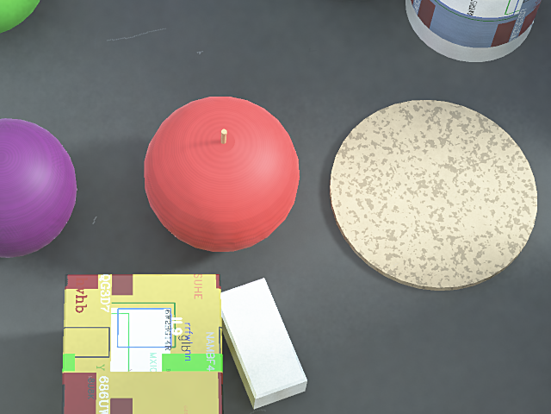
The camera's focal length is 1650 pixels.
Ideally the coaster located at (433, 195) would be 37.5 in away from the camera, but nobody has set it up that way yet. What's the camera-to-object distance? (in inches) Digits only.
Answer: 32.4
